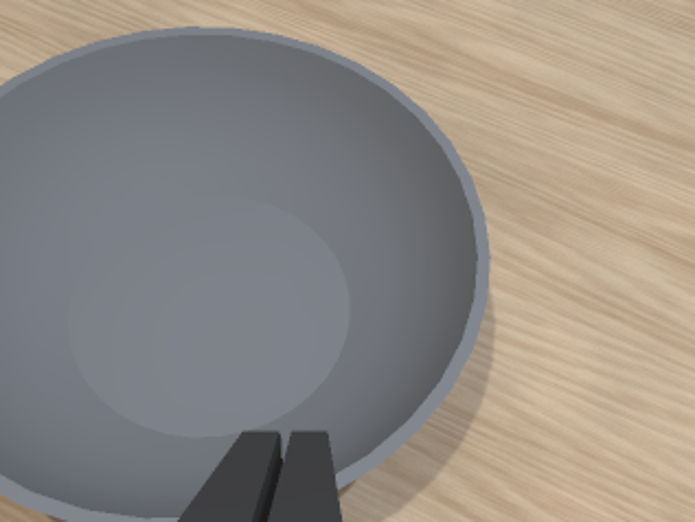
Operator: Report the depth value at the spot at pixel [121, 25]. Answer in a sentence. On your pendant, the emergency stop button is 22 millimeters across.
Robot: The spot at pixel [121, 25] sits about 277 millimeters away.
